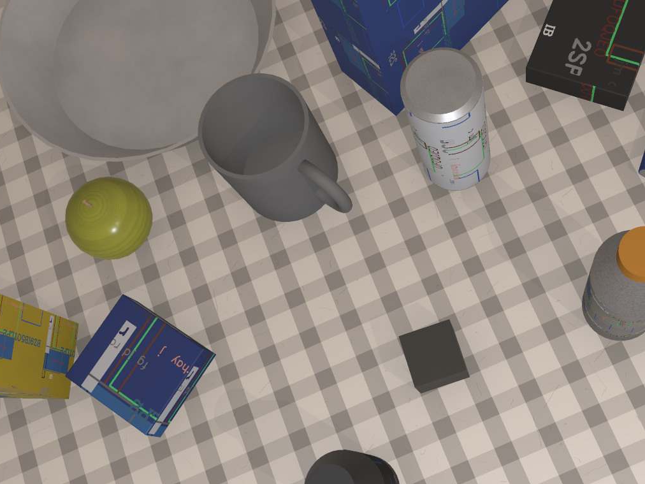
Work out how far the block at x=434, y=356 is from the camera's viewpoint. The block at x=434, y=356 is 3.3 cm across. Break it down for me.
Physical size = 3.3 cm, as given
Opposite edges: (408, 365), (460, 347)
Size in the image = √((460 − 408)² + (365 − 347)²) = 55 px
Focal length ≈ 850 px
Depth = focal length × physical size / size in the image = 850 × 3.3 / 55 = 51.0 cm
